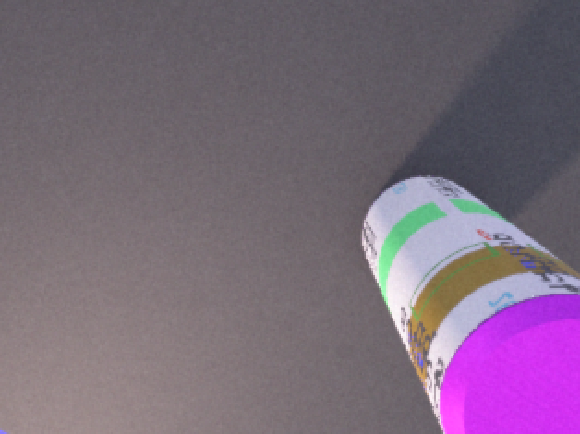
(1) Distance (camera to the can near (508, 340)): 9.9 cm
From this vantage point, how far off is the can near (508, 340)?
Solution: 9.9 cm.
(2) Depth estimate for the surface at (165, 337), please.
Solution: Roughly 20.7 cm.
